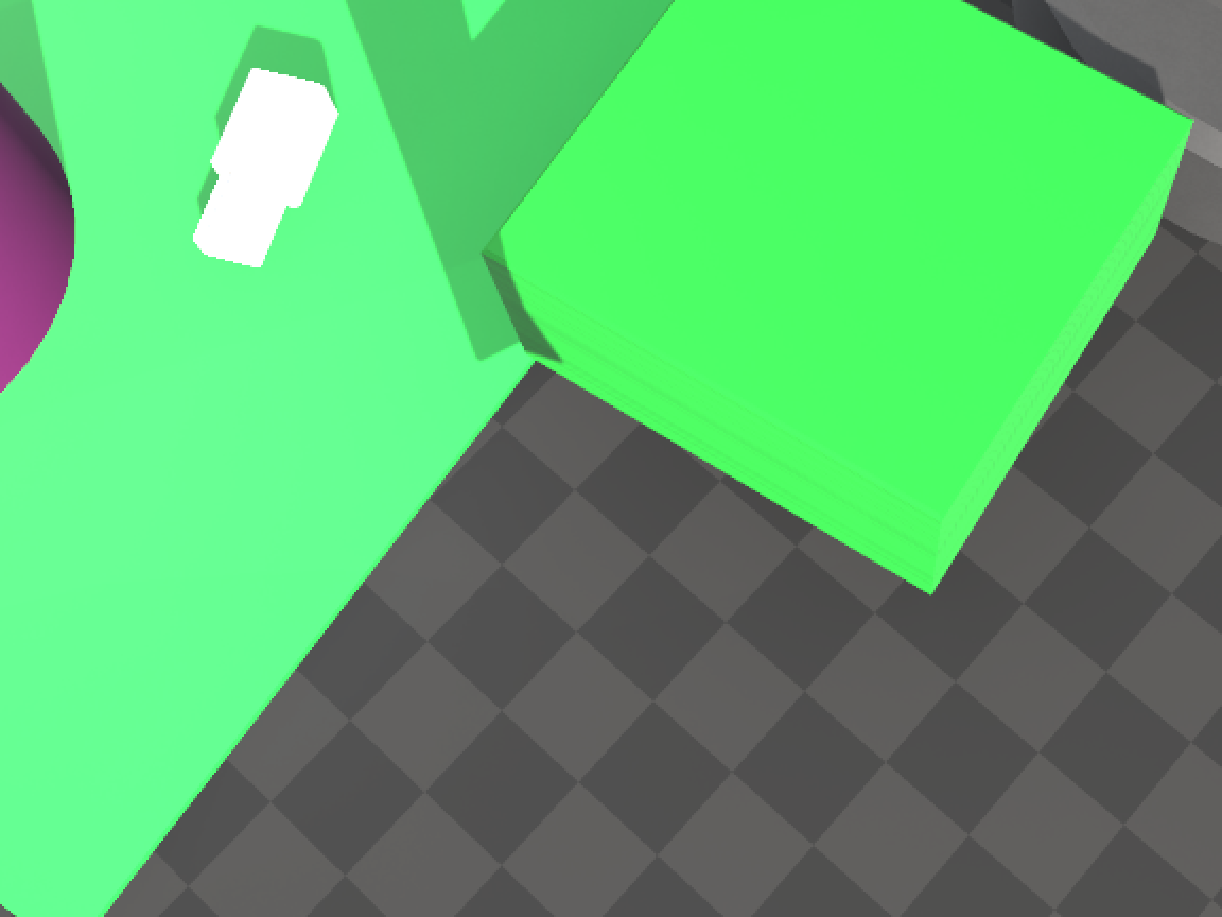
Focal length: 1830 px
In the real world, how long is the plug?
Approx. 3.8 centimeters
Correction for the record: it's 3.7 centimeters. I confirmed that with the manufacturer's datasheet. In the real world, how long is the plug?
3.7 centimeters
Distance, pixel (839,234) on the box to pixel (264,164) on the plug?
Approx. 11.5 centimeters
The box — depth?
Approx. 29.6 centimeters
